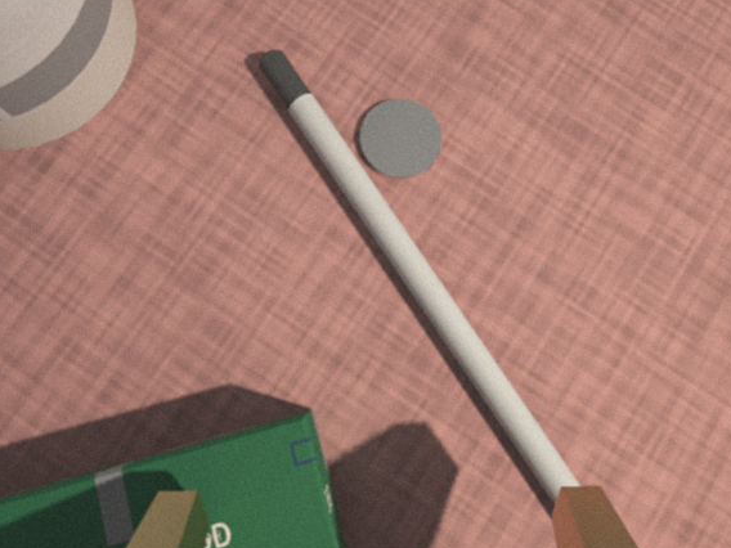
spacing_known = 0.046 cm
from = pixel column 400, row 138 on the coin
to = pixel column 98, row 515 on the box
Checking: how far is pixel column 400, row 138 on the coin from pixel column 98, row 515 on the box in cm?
That 0.046 cm doesn't fit this picture. I'd estimate 10.5 cm.
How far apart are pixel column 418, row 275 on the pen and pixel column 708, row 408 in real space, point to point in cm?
7.6 cm
